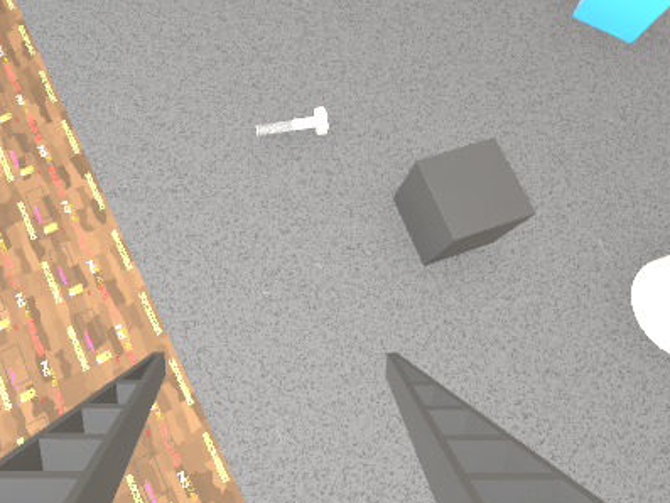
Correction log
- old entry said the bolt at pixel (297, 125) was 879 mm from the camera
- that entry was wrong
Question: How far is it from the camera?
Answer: roughly 327 mm

